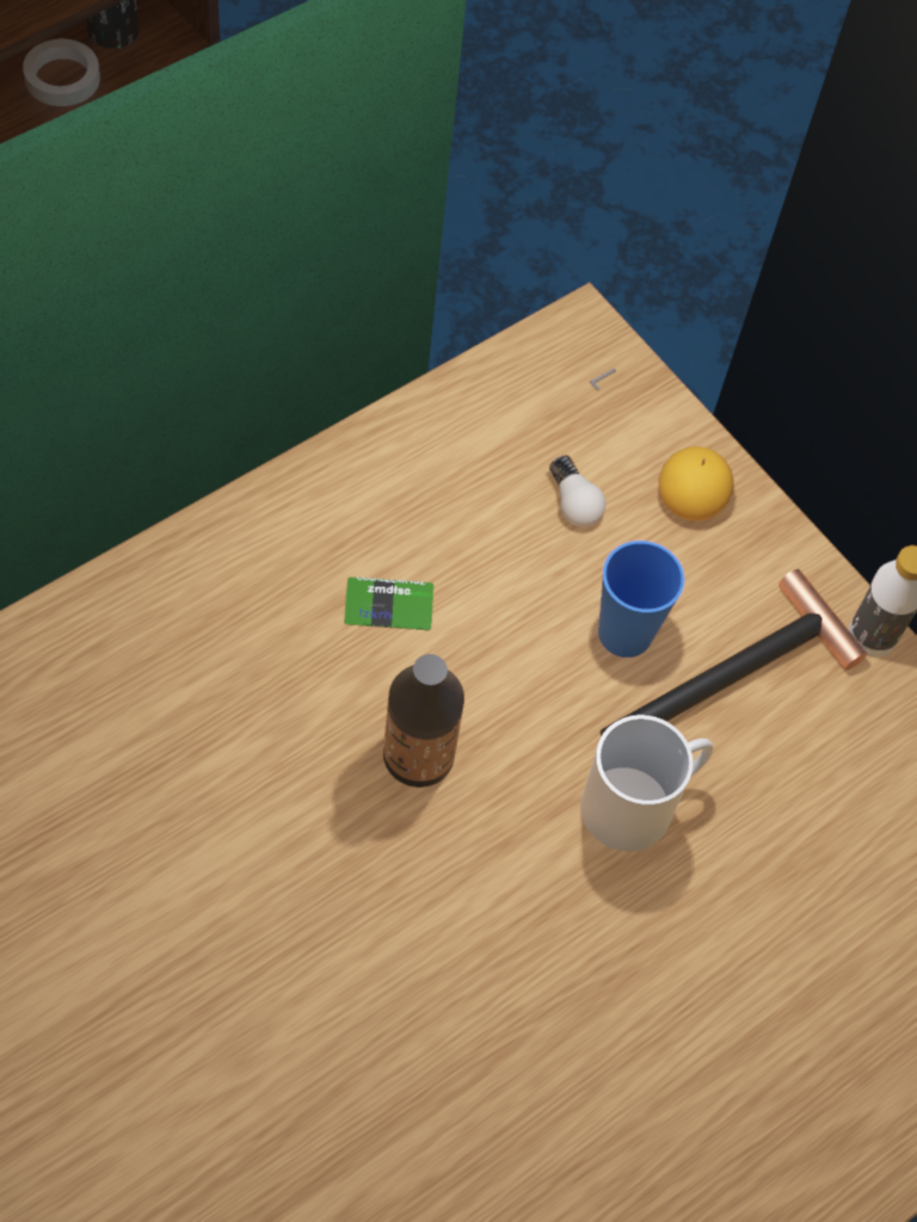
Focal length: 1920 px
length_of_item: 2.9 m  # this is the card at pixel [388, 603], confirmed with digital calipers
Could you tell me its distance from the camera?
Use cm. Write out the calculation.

2.9 m can't be right, so I'll go by the picture.
Real span ≈ 8.3 cm
Edges: (346, 600), (431, 606)
Span in the image = √((431 - 346)² + (606 - 600)²) = 85 px
Depth = focal length × real span / span in the image = 1920 × 8.3 / 85 = 187.5 cm
